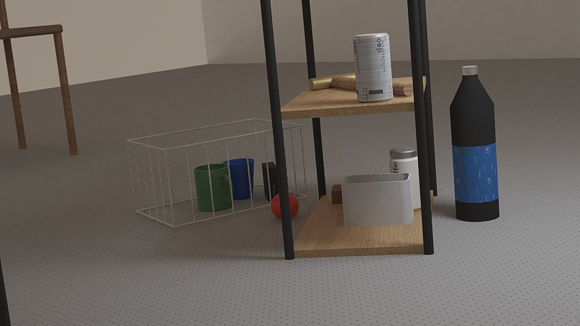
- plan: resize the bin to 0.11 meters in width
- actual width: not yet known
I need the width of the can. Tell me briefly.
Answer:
roughly 0.07 meters
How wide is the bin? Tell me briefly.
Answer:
About 0.14 meters.
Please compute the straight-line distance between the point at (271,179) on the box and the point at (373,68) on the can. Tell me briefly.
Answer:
Looks like 0.61 meters.
